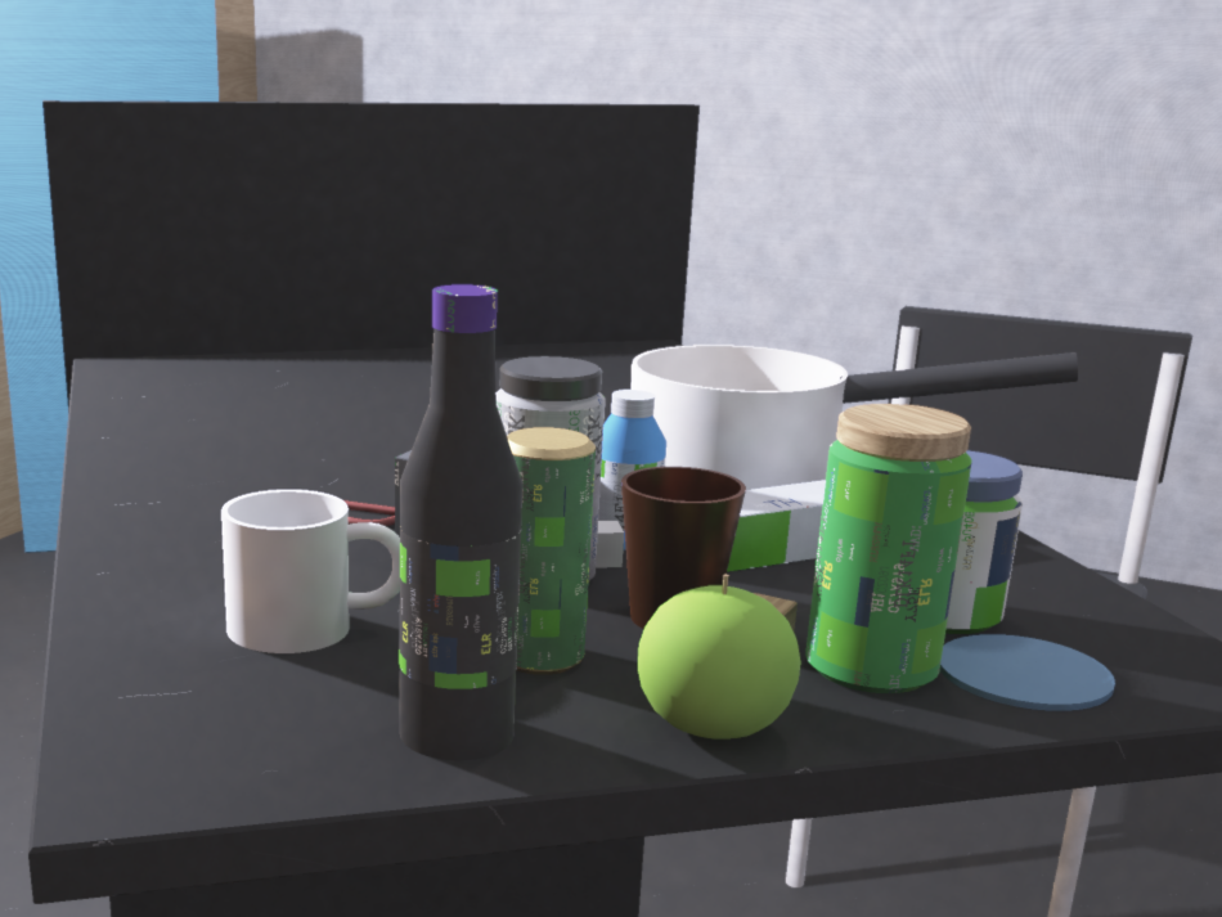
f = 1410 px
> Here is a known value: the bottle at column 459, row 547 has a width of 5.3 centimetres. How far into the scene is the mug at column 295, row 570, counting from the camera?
The camera is 74.7 centimetres from the mug at column 295, row 570.
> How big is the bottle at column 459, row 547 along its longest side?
It's 21.5 centimetres long.
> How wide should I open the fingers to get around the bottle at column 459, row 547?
The stated value is 5.3 centimetres.
